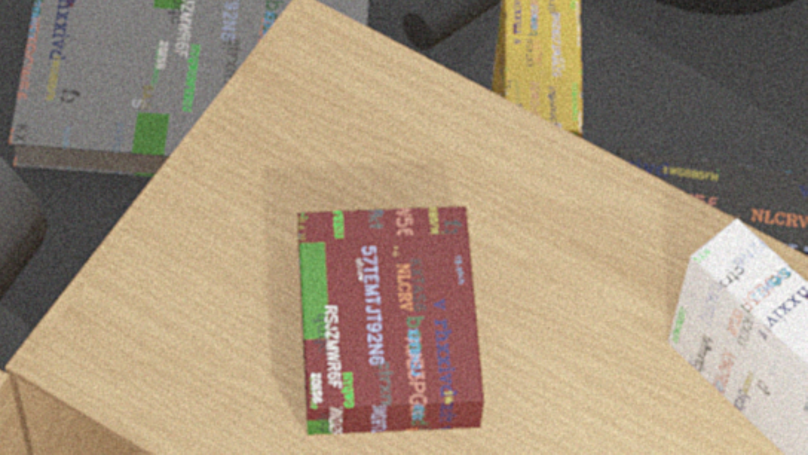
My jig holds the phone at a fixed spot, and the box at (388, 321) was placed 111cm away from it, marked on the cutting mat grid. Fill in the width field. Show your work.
Depth ≈ 111.0 cm (given)
Edges: (301, 324), (476, 316)
Size in pixels = √((476 - 301)² + (324 - 316)²) = 175 px
Focal length ≈ 2420 px
Actual size = depth · size in pixels / focal length = 111.0 · 175 / 2420 = 8.0 cm
